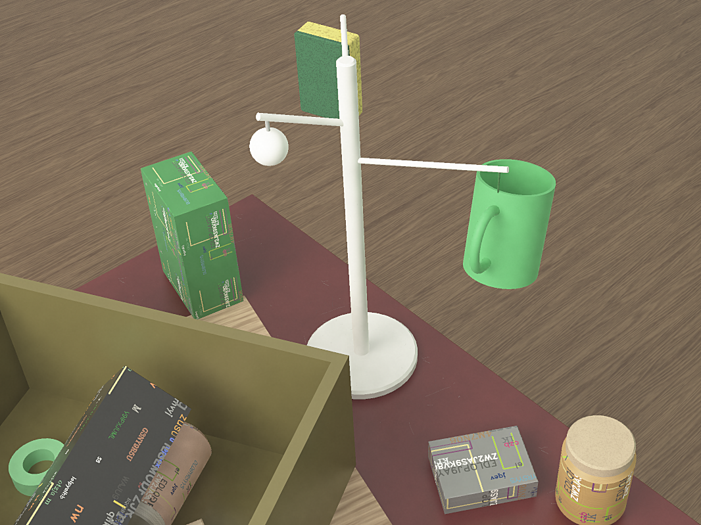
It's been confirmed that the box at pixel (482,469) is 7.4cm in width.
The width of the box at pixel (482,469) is 7.4cm.
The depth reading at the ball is 69.4cm.
